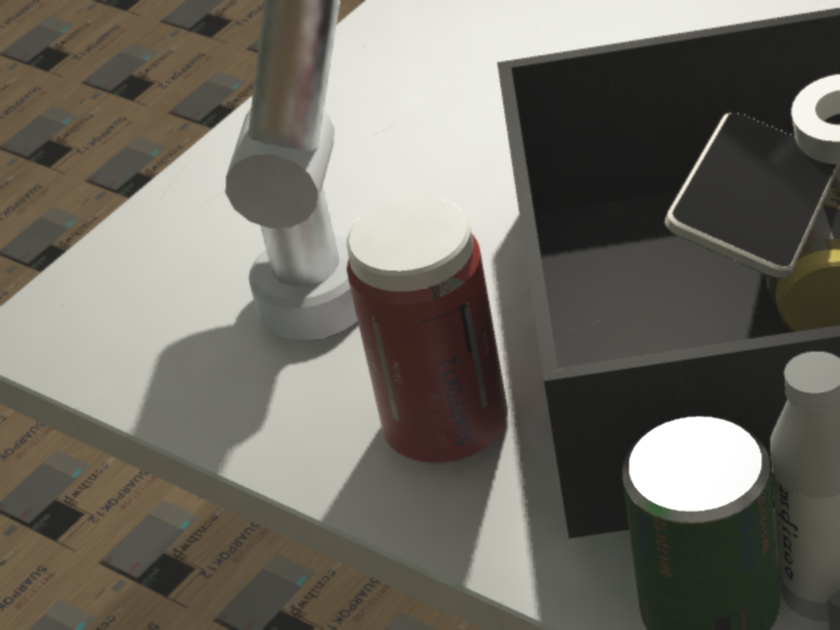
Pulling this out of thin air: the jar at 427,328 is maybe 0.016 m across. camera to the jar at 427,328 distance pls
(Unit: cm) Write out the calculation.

True span ≈ 7.5 cm
Endpoints: (362, 343), (491, 314)
Span in pixels = √((491 − 362)² + (343 − 314)²) = 132 px
Focal length ≈ 2250 px
Depth = focal length × true span ÷ span in pixels = 2250 × 7.5 ÷ 132 = 127.8 cm
